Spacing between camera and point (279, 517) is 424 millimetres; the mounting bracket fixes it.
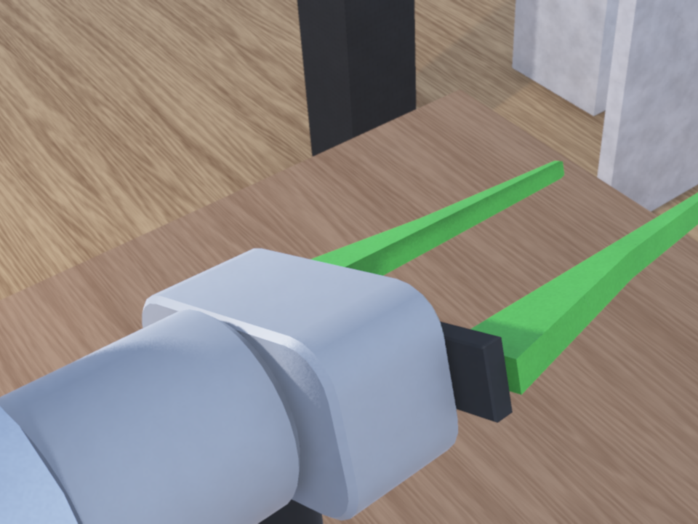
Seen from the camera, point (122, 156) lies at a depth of 2179 millimetres.
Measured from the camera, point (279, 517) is 424 millimetres away.
